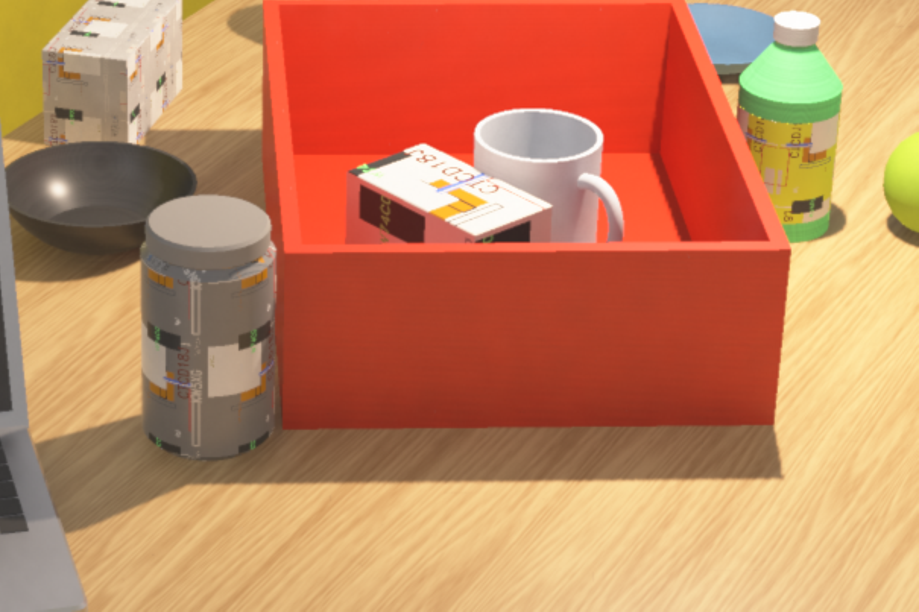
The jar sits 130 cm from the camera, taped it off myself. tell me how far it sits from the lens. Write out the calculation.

Depth = 130.0 cm (given)
Answer: 130.0 cm
